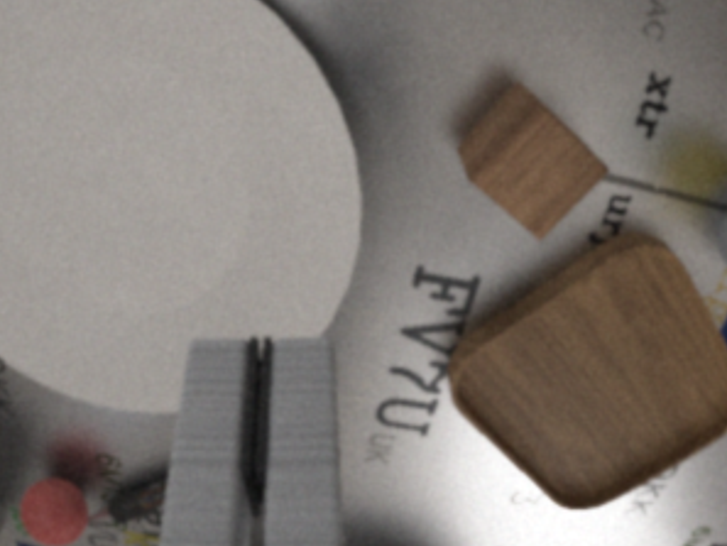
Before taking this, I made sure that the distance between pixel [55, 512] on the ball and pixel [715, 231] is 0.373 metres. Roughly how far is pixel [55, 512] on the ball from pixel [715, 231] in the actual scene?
0.373 metres
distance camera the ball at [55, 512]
Depth: 0.309 metres.
